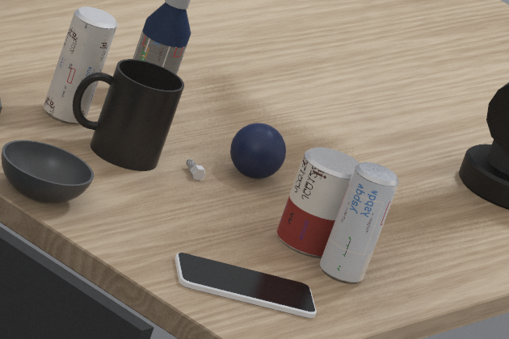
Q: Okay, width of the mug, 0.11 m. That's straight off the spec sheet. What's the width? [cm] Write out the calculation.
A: Real size: about 11.0 cm (as stated)
There's nothing to calculate: the width is 11.0 cm.
